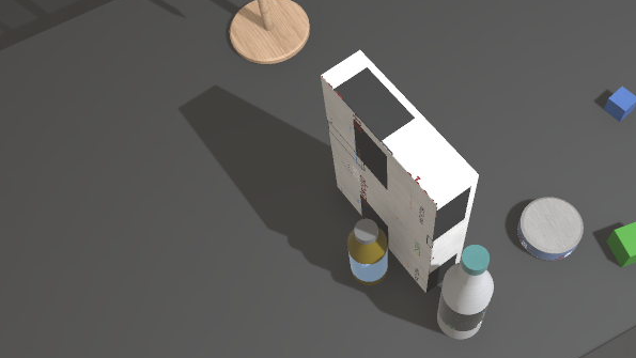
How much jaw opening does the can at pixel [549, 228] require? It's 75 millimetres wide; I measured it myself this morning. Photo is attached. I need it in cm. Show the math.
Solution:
Actual size = 7.5 cm (given)
There's nothing to calculate: the width is 7.5 cm.
